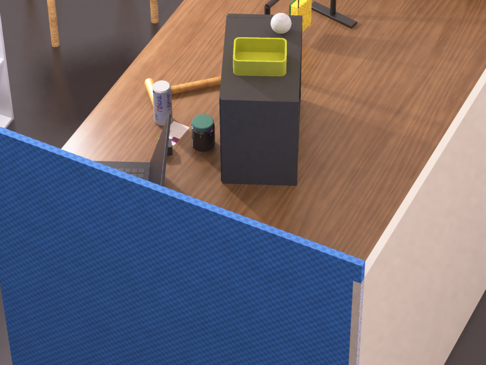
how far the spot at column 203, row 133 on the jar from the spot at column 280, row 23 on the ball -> The straight-line distance between the spot at column 203, row 133 on the jar and the spot at column 280, row 23 on the ball is 1.3 ft.
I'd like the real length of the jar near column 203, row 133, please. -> The overall length of the jar near column 203, row 133 works out to 0.4 ft.
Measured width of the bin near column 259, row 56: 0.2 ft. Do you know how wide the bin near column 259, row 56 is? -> The bin near column 259, row 56 has a width of 0.2 ft.
